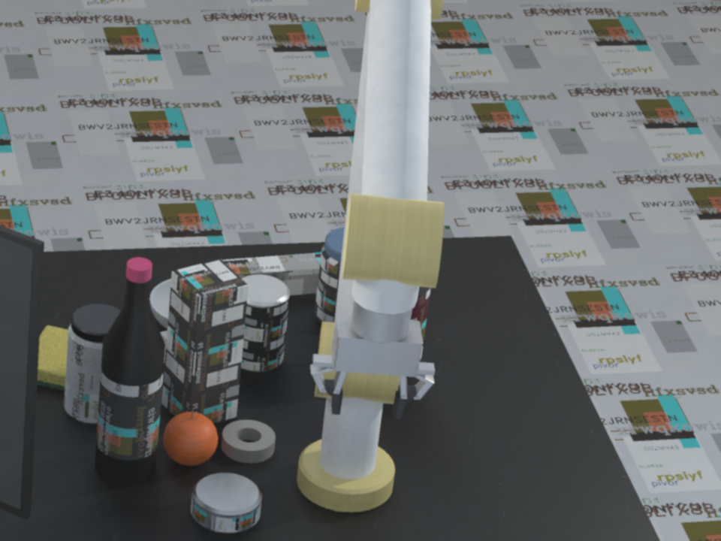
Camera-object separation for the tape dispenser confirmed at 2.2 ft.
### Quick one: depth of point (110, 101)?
19.4 ft

